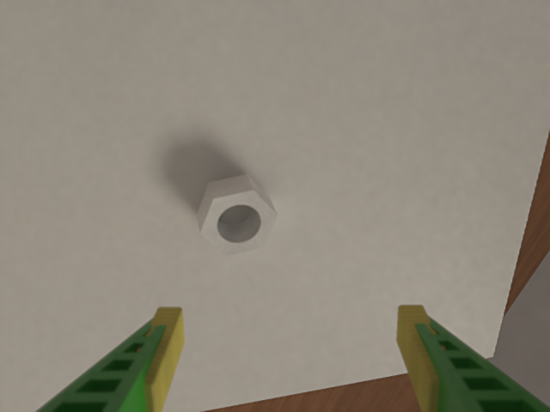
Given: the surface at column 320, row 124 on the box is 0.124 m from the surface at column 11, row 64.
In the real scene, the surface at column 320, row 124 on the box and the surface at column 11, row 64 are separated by 0.124 m, point to point.
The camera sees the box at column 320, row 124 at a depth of 0.244 m.
